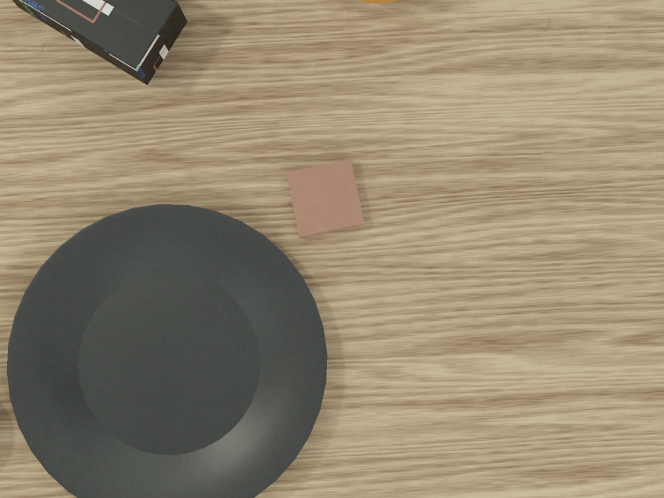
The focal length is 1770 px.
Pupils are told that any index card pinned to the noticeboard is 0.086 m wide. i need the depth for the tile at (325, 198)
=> Measured from the camera, the tile at (325, 198) is 1.35 m away.
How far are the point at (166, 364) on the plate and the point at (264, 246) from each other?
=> In the real scene, the point at (166, 364) on the plate and the point at (264, 246) are separated by 0.12 m, point to point.
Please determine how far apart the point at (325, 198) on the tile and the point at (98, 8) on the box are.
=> As the crow flies, the point at (325, 198) on the tile to the point at (98, 8) on the box is 0.22 m.
